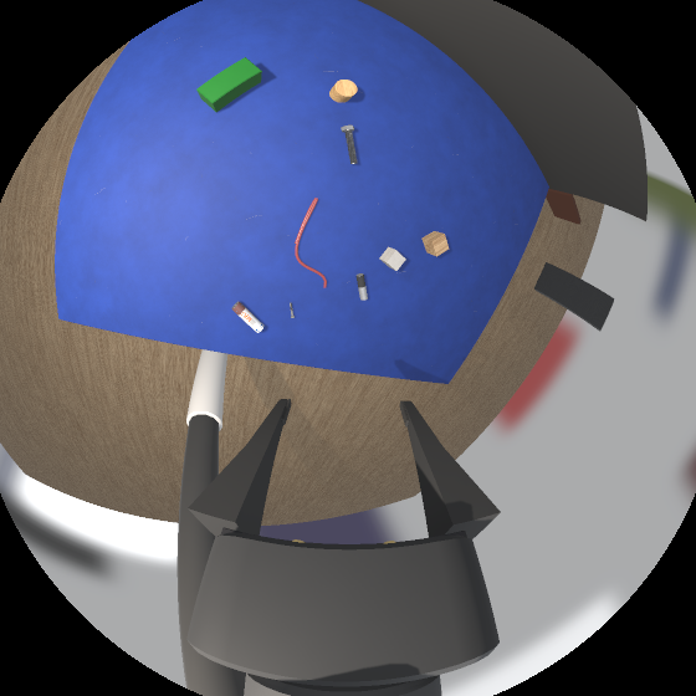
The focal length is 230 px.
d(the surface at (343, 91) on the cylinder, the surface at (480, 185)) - 0.355 m.
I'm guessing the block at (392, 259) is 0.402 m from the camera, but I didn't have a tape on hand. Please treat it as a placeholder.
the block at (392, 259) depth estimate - 0.39 m.
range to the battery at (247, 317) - 0.369 m.
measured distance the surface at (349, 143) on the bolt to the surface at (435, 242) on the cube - 0.237 m.
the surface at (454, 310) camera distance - 0.556 m.
